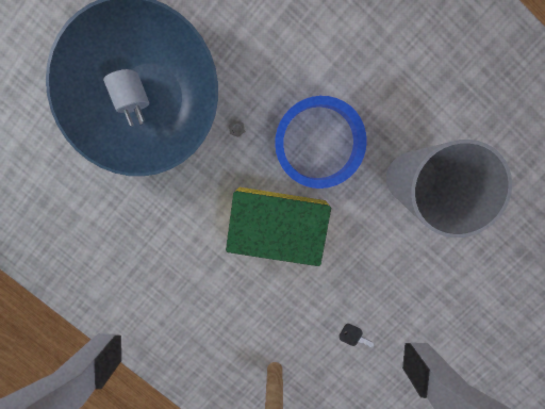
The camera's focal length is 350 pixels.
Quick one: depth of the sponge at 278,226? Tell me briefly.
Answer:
Somewhere near 35.5 centimetres.
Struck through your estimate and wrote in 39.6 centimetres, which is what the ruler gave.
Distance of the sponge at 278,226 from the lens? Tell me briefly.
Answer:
39.6 centimetres, as you mentioned.
